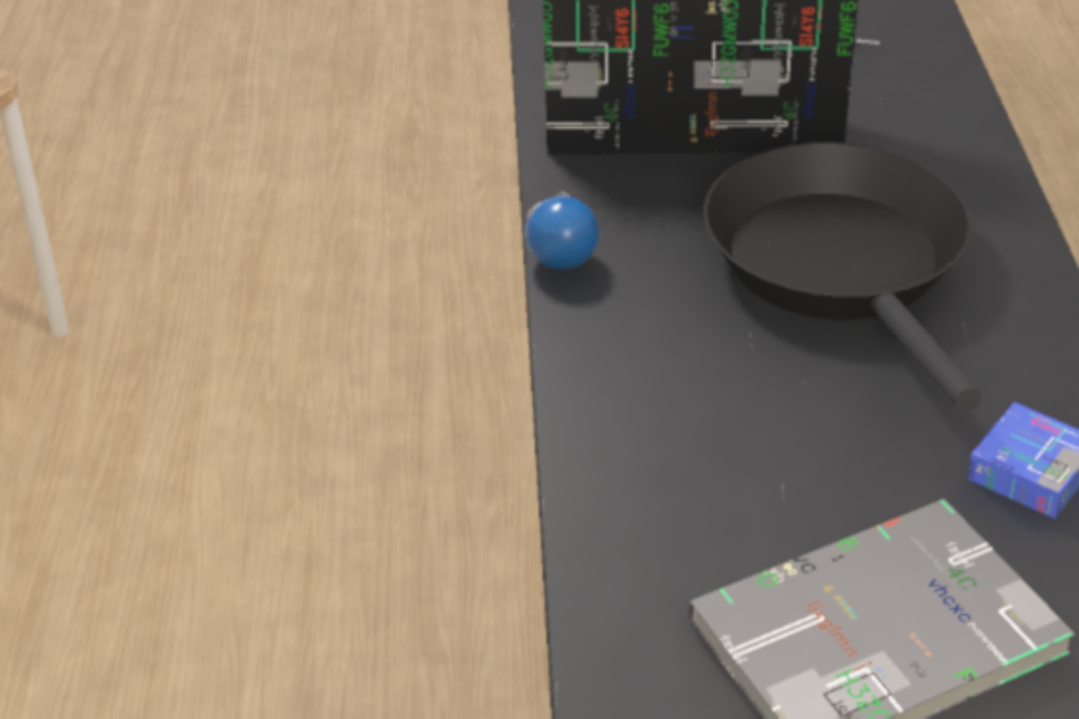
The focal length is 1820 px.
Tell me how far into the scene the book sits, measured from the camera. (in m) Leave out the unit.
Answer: 1.3
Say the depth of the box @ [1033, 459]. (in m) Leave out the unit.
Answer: 1.42
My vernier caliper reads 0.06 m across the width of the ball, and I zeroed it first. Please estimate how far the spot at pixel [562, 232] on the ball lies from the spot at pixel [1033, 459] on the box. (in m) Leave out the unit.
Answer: 0.43
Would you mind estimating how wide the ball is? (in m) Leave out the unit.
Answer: 0.06
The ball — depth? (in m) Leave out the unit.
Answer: 1.53
